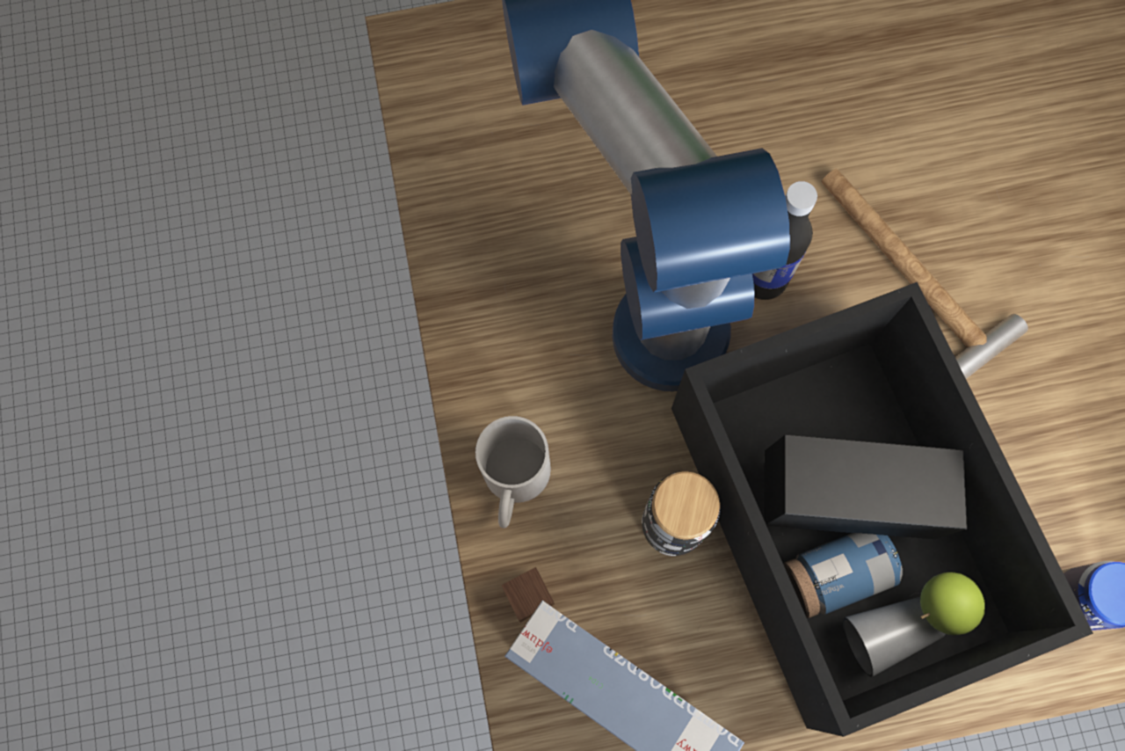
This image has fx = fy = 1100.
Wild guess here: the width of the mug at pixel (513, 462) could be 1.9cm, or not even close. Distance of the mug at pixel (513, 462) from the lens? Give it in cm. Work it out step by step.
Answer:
Actual size ≈ 7.6 cm
Endpoints: (485, 479), (548, 456)
Size in the image = √((548 - 485)² + (479 - 456)²) = 67 px
Depth = focal length · actual size / size in the image = 1100 · 7.6 / 67 = 124.8 cm
